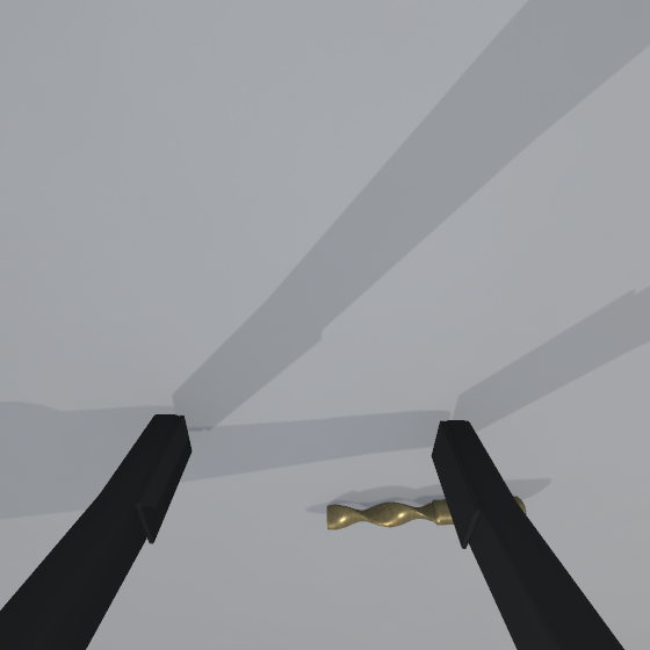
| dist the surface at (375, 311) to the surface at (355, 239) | 2 cm |
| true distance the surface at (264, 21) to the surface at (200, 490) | 15 cm |
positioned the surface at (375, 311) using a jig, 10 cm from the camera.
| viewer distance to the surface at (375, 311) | 10 cm |
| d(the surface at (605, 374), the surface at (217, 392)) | 12 cm |
